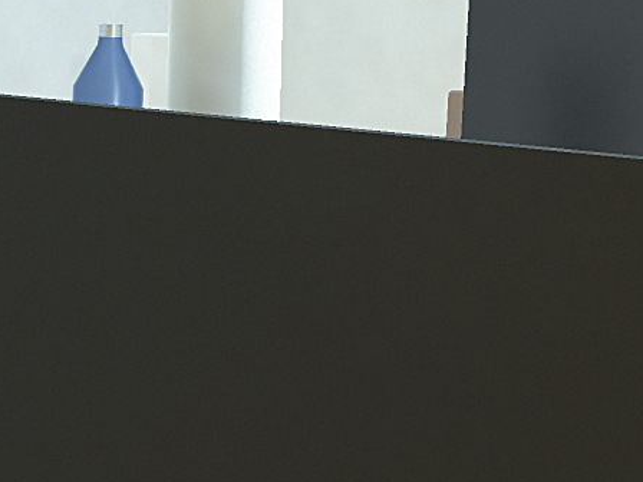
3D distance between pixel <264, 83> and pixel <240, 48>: 0.1 feet
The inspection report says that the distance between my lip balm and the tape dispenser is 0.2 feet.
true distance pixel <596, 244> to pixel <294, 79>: 15.3 feet
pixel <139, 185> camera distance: 5.2 feet
